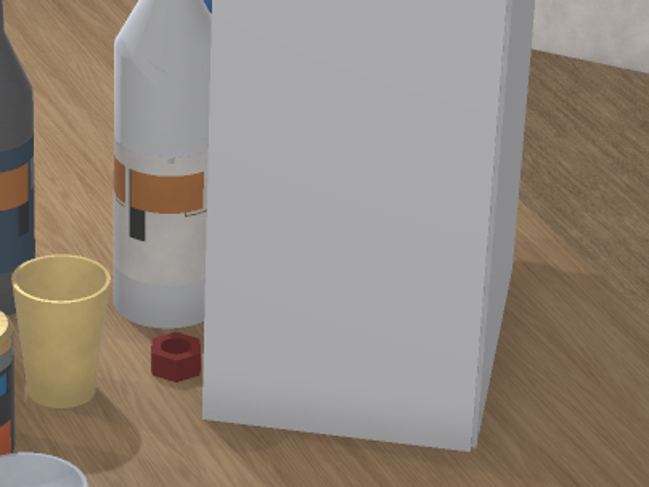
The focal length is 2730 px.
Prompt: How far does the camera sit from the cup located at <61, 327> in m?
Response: 2.05 meters.

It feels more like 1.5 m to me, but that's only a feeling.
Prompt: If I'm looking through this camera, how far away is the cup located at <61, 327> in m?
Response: 2.05 meters.

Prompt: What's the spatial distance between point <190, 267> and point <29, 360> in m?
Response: 0.17 meters.

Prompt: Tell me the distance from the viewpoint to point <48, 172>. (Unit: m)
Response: 2.44 meters.

